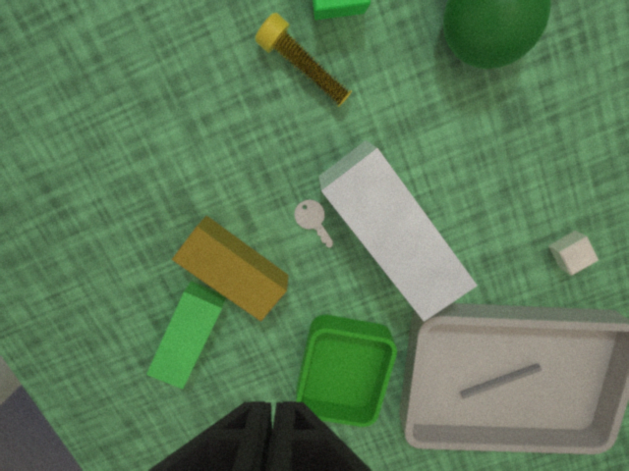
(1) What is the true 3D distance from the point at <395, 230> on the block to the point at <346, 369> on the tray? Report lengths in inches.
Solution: 6.5
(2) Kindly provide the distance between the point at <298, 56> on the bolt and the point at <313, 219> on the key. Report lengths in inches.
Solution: 5
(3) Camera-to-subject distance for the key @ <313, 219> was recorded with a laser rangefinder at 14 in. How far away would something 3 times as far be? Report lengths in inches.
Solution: 42
